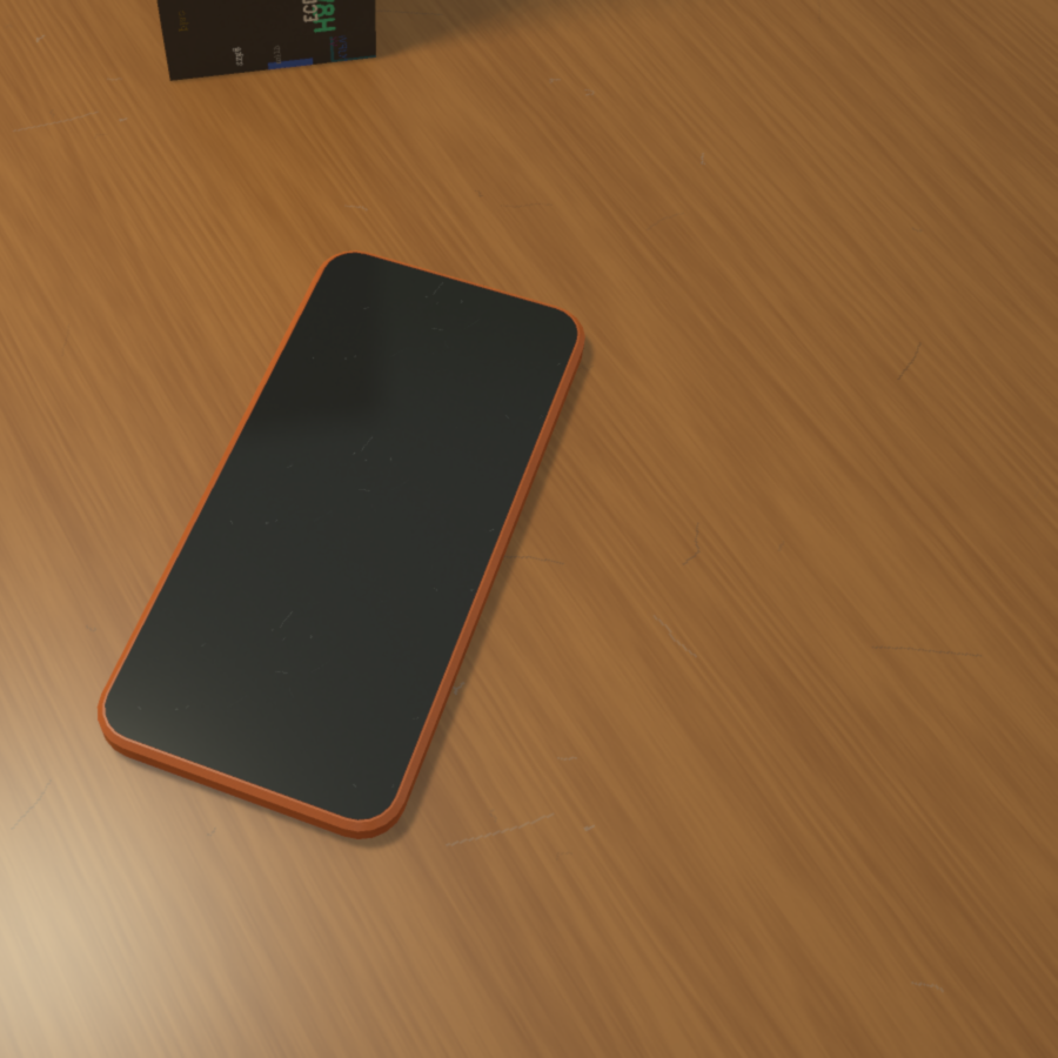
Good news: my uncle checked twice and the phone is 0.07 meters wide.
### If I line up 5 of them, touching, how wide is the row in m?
0.35 m.

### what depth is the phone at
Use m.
0.362 m.

